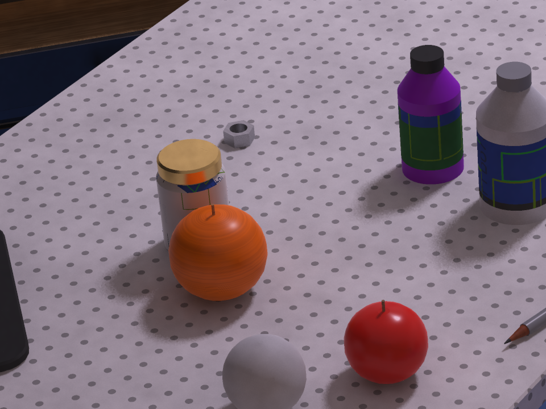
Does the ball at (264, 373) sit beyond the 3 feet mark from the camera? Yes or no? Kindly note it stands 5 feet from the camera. yes
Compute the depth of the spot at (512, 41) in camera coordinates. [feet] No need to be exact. 6
